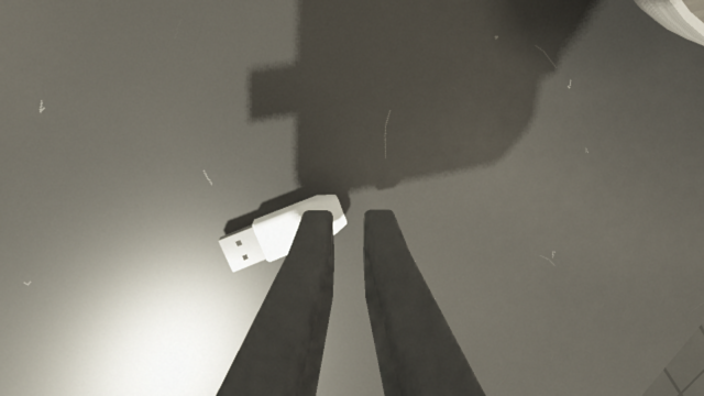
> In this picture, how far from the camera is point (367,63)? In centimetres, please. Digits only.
12.3
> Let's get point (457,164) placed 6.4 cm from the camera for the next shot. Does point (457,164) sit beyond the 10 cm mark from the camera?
Yep.
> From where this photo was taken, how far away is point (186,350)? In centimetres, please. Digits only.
12.6
